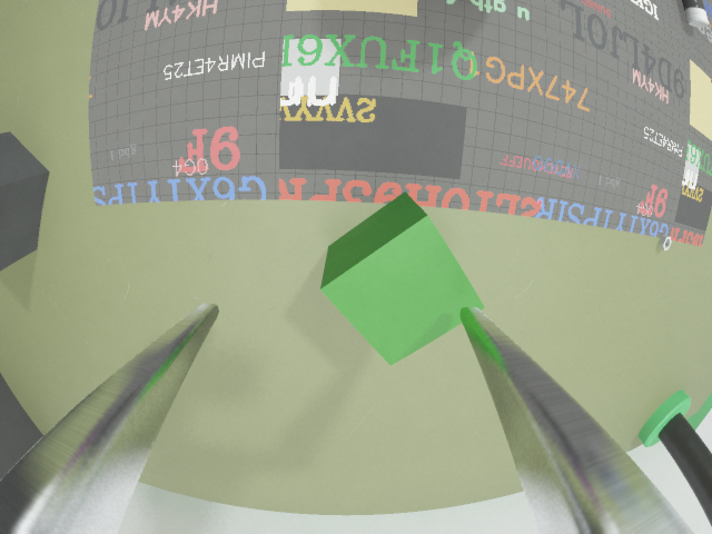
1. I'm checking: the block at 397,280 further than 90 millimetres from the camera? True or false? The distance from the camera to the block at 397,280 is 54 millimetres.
False
